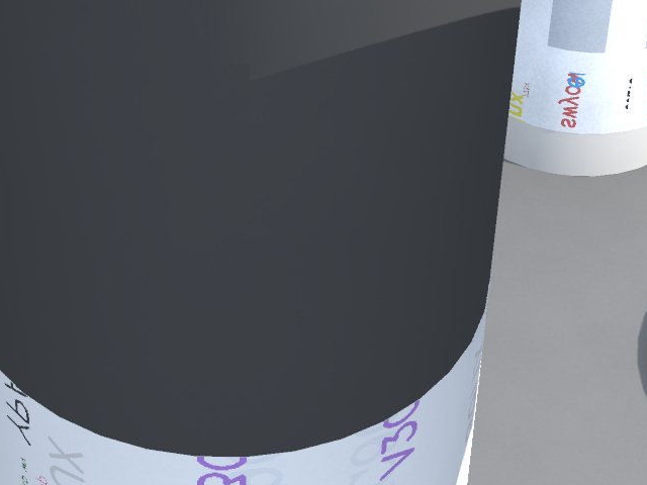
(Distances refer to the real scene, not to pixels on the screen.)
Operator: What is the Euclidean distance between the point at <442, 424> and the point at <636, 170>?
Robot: From the point at <442, 424> to the point at <636, 170> it is 276 mm.
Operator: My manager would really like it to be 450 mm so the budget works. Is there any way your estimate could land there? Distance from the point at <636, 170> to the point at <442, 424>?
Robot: The direct distance between the point at <442, 424> and the point at <636, 170> works out to 276 mm.
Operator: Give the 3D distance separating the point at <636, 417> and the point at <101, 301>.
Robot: Between the point at <636, 417> and the point at <101, 301>, the distance is 264 mm.
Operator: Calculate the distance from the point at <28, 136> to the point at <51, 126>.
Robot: In the real scene, the point at <28, 136> and the point at <51, 126> are separated by 6 mm, point to point.
